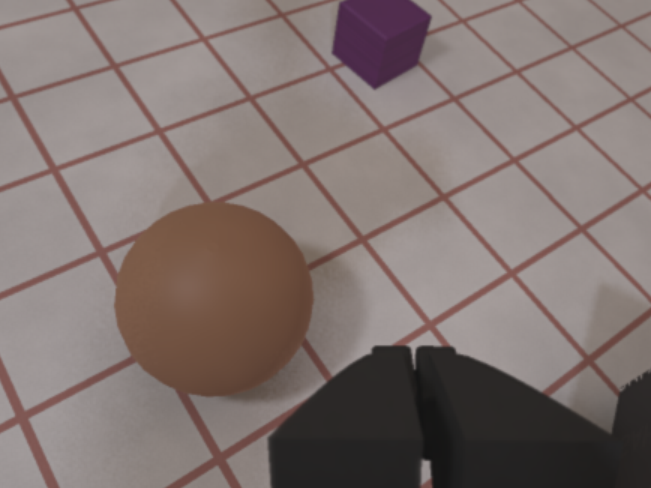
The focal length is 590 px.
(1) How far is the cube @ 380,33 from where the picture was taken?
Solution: 11.6 in
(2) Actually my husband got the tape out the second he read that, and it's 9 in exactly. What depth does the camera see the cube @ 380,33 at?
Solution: 9 in
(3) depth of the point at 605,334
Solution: 7.8 in
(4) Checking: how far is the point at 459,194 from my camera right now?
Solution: 8.8 in
